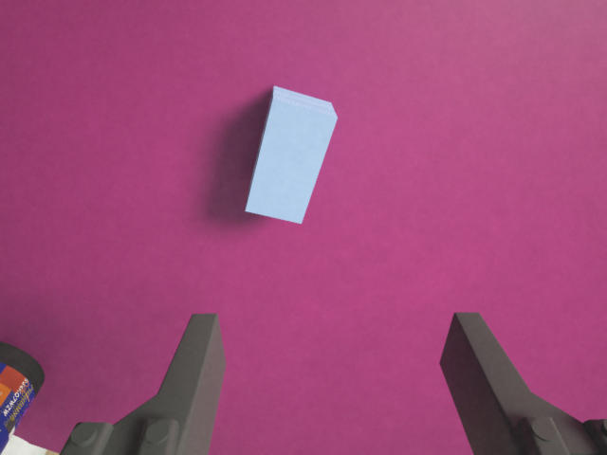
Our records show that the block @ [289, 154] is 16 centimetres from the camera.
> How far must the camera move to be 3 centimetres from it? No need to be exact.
13 centimetres.
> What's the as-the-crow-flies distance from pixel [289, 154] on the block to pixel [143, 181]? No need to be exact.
About 8 centimetres.
